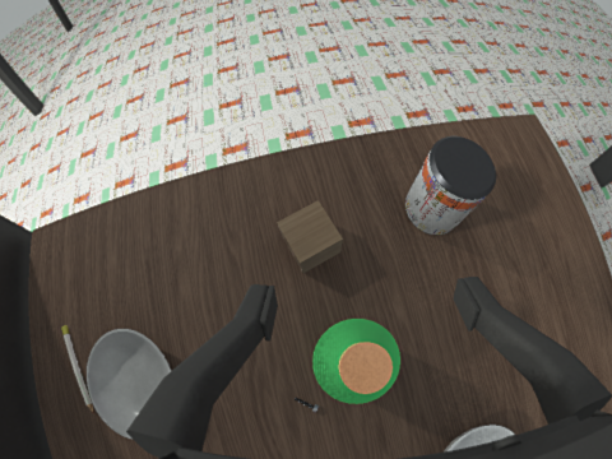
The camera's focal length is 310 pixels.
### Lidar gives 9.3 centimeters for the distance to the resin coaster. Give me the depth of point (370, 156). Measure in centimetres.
40.1 centimeters.

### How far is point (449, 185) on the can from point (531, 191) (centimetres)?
23 centimeters.

